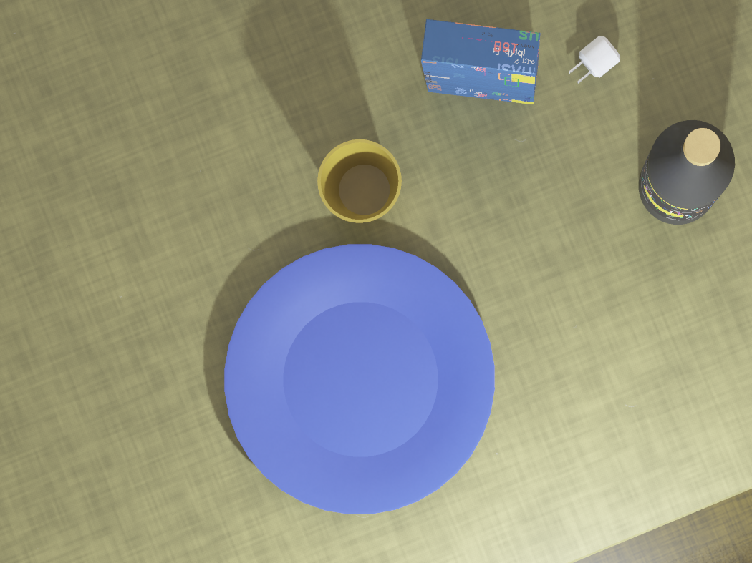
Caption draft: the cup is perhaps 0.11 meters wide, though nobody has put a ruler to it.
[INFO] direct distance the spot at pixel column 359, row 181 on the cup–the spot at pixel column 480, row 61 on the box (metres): 0.24
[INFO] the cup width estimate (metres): 0.08
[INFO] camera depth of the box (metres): 2.14
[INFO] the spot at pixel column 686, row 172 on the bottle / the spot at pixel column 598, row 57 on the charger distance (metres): 0.26
